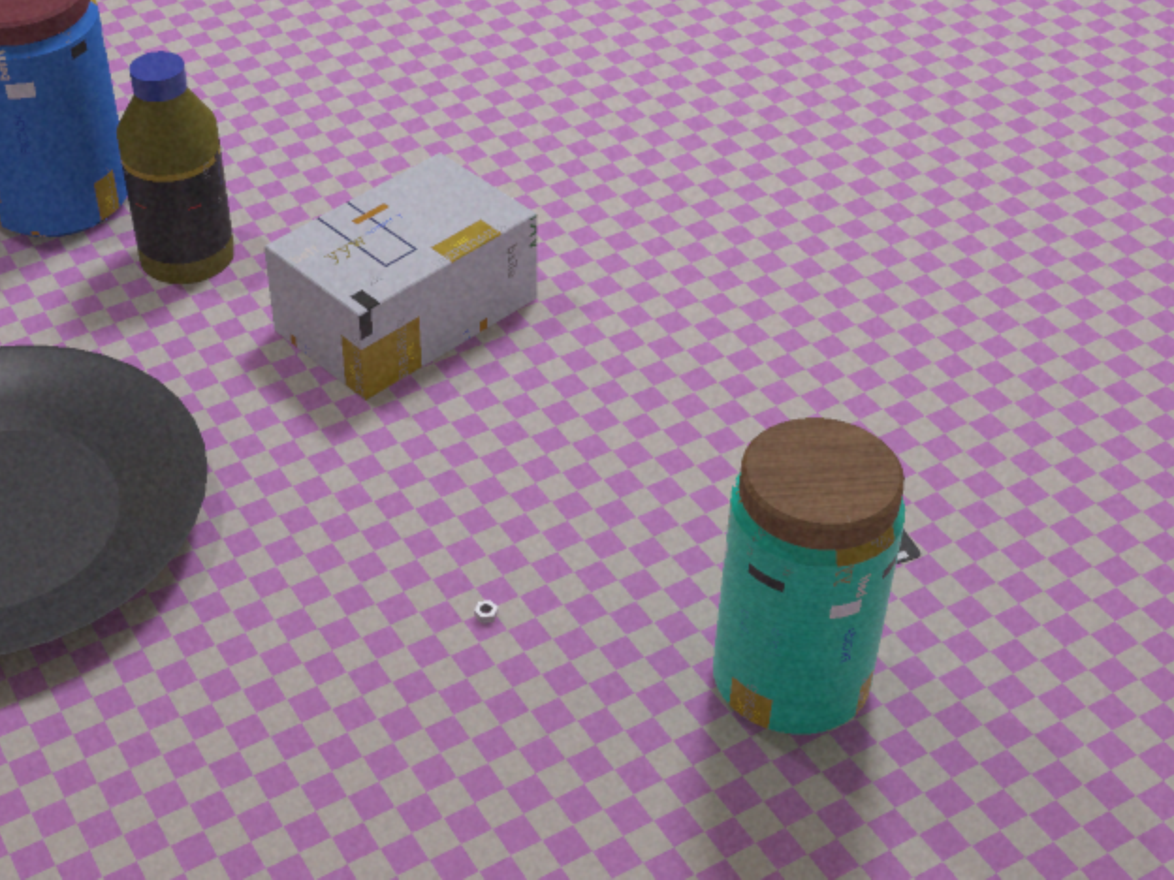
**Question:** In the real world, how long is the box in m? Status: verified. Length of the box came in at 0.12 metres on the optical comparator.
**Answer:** 0.12 metres.

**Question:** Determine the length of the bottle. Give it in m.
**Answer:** 0.109 metres.

